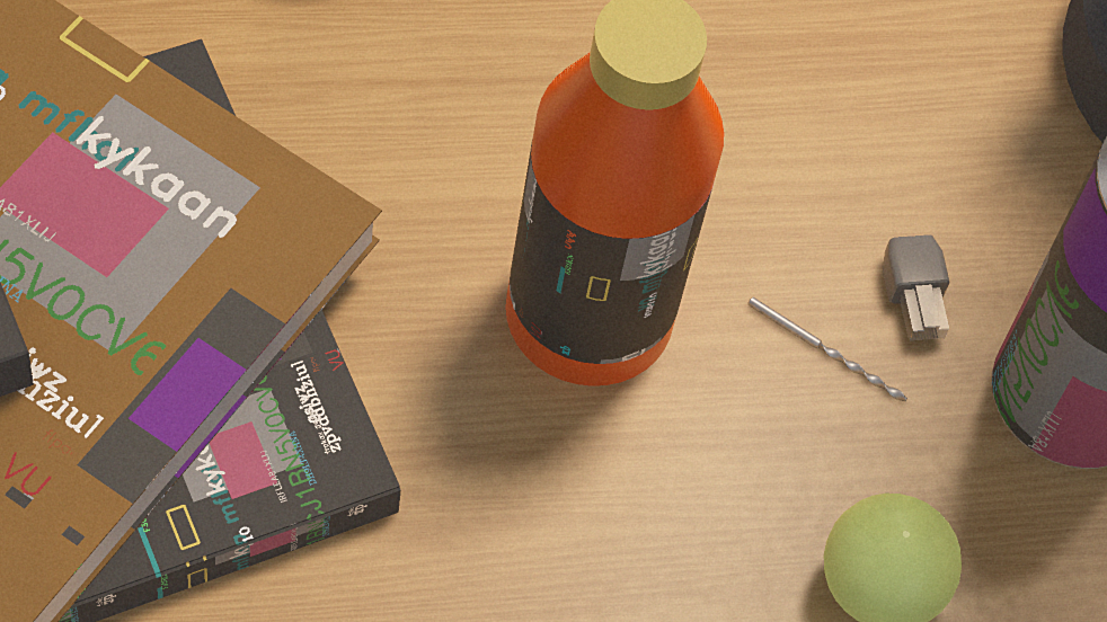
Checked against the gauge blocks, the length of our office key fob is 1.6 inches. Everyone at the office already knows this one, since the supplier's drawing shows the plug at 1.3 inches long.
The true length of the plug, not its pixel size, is 1.3 inches.
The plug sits 33.1 inches from the camera.
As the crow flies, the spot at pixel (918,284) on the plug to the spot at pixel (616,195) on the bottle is 5.7 inches.
